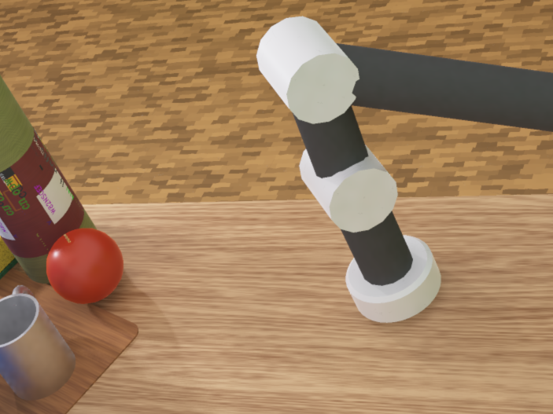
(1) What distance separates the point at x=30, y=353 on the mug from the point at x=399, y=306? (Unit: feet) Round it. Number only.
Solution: 1
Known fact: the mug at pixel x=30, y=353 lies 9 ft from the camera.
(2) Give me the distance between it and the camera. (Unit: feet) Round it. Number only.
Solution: 9
